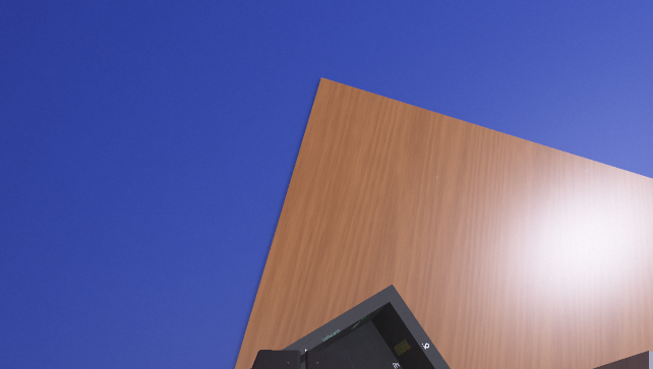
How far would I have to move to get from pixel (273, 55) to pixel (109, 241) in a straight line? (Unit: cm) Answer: 16.3
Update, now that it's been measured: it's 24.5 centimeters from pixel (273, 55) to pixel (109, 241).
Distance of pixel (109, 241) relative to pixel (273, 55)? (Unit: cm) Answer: 24.5
